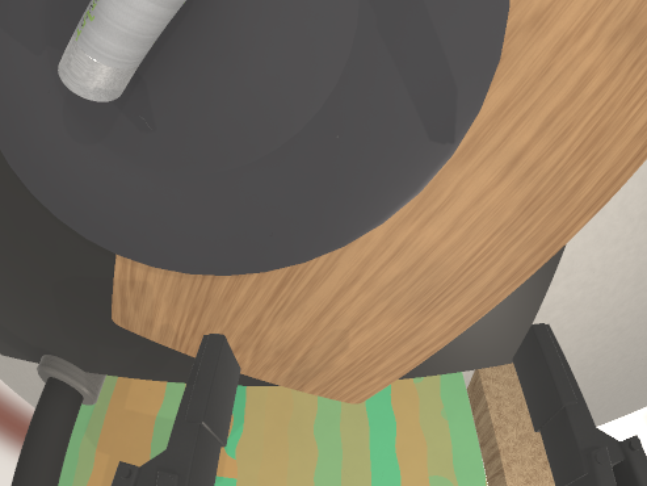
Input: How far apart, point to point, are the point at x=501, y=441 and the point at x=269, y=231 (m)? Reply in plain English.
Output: The point at x=501, y=441 and the point at x=269, y=231 are 1.875 meters apart.
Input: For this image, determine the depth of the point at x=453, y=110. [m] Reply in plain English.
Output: The point at x=453, y=110 is at a depth of 0.126 meters.
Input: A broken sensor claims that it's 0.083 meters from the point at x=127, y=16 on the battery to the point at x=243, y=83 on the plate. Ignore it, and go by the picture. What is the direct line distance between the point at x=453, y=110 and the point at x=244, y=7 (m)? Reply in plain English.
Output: The distance from the point at x=453, y=110 to the point at x=244, y=7 is 0.094 meters.
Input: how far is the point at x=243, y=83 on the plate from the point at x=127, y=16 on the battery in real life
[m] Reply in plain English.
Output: The distance from the point at x=127, y=16 on the battery to the point at x=243, y=83 on the plate is 0.057 meters.
